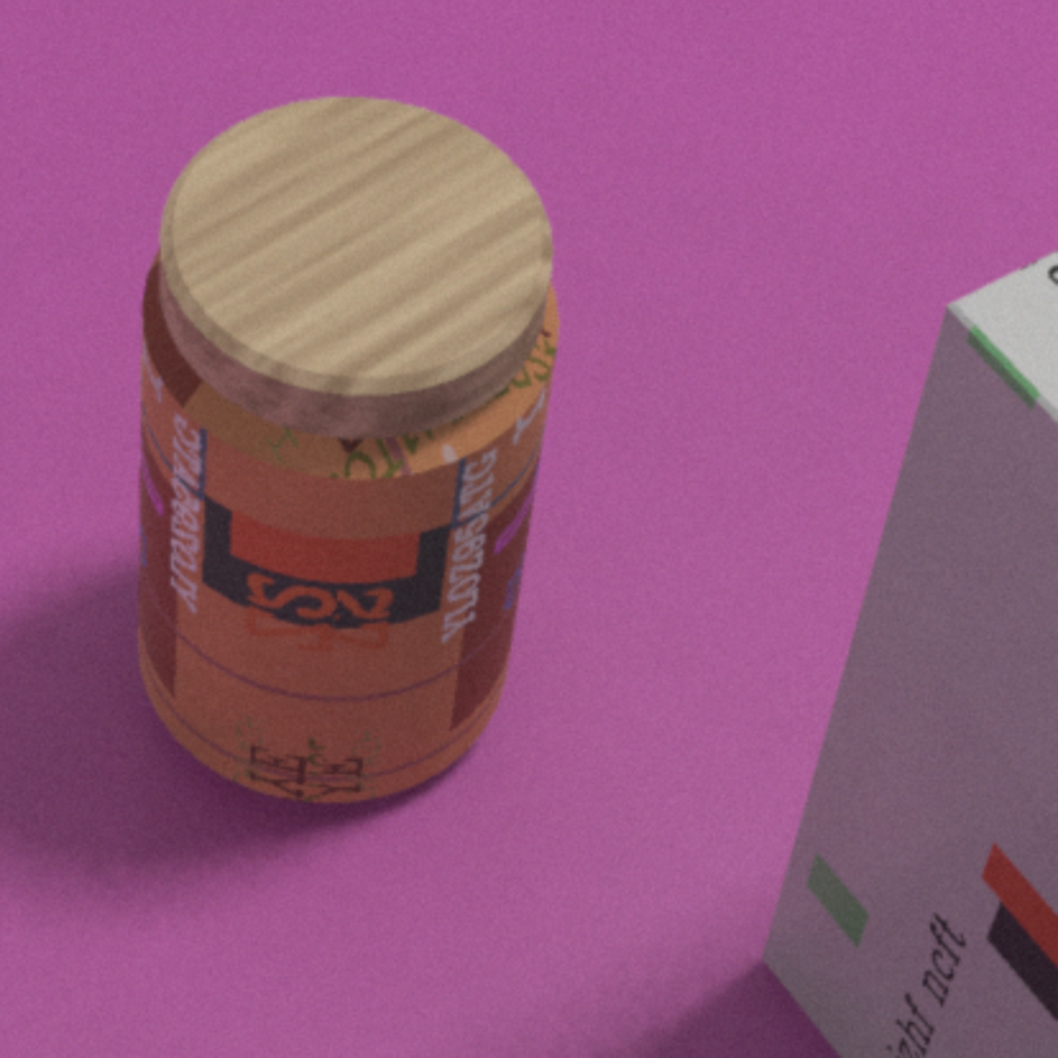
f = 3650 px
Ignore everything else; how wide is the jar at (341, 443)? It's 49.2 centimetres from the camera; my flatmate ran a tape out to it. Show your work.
Distance from the camera = 49.2 cm (your figure)
Edges: (142, 447), (541, 452)
Apparent size = √((541 - 142)² + (452 - 447)²) = 399 px
Real size = distance from the camera · apparent size / focal length = 49.2 · 399 / 3650 = 5.4 cm
